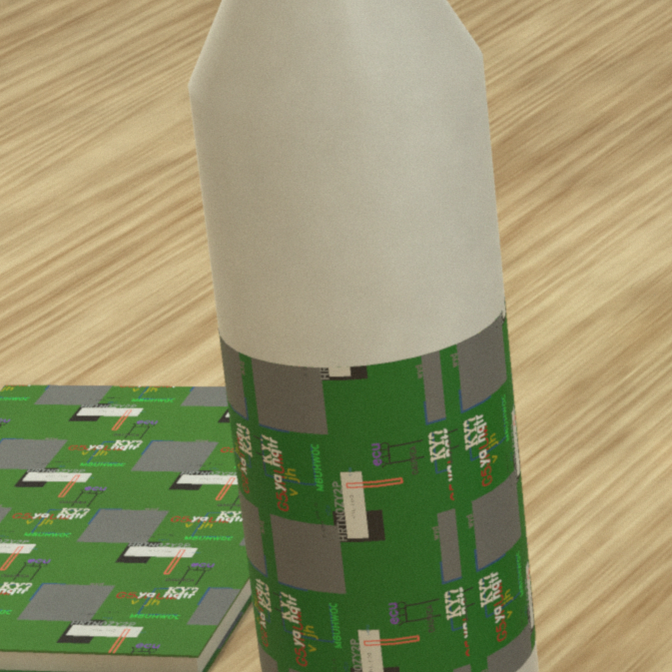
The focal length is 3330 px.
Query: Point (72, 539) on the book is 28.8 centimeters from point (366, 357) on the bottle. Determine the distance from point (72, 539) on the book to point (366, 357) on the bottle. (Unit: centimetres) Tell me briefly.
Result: Straight-line distance, point (72, 539) on the book to point (366, 357) on the bottle: 28.8 centimeters.
